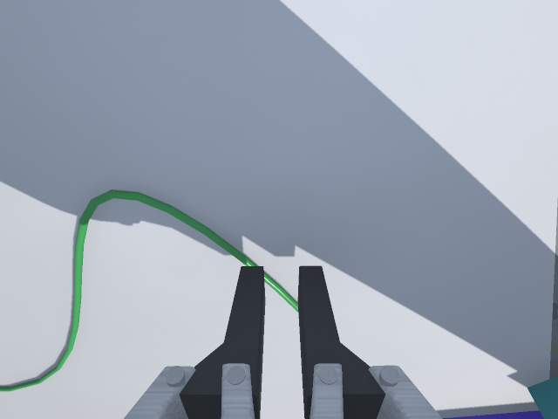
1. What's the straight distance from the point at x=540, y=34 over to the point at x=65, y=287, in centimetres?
19.5
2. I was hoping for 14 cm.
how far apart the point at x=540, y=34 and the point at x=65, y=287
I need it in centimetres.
19.5
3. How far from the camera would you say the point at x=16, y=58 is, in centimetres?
8.8
